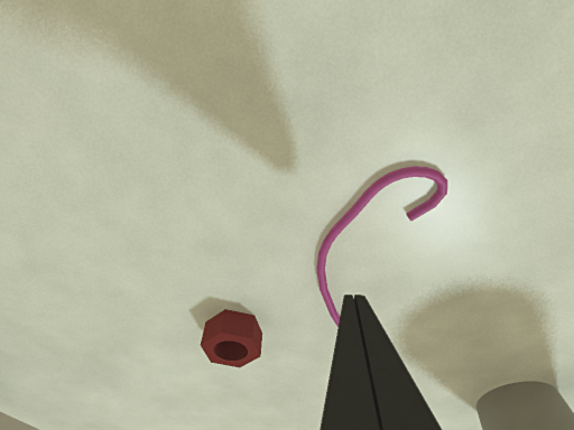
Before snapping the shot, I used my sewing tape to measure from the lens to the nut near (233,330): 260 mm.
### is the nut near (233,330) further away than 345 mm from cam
no

